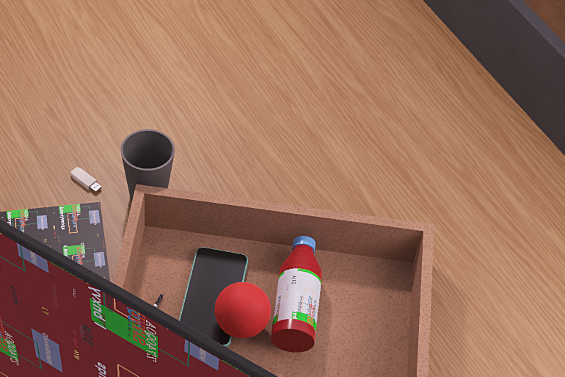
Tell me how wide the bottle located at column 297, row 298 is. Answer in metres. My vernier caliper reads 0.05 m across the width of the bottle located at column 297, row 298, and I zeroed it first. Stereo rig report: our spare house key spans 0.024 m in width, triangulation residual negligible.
I'll go with the given 0.05 m.
